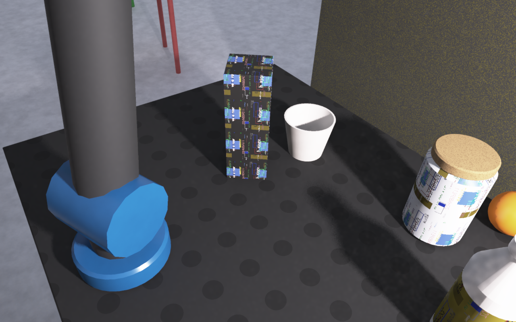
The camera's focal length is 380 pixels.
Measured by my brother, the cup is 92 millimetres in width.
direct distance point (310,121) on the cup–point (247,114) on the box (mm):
216
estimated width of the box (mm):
76
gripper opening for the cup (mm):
92
